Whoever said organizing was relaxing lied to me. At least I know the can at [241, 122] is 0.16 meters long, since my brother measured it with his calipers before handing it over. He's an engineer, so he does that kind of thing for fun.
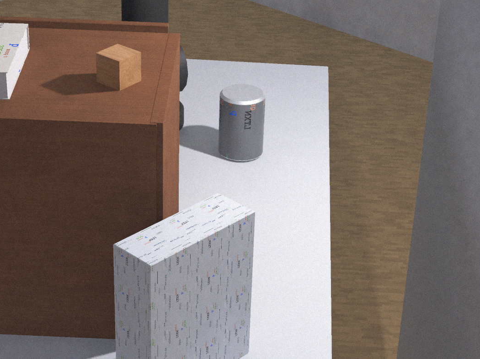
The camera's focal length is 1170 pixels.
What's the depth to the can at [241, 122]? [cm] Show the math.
True size: about 16.0 cm (your figure)
Edge pixels: (240, 161), (242, 84)
Size in pixels = sqrt((242 - 240)^2 + (161 - 84)^2) = 77 px
Depth = focal length * true size / size in pixels = 1170 * 16.0 / 77 = 243.1 cm
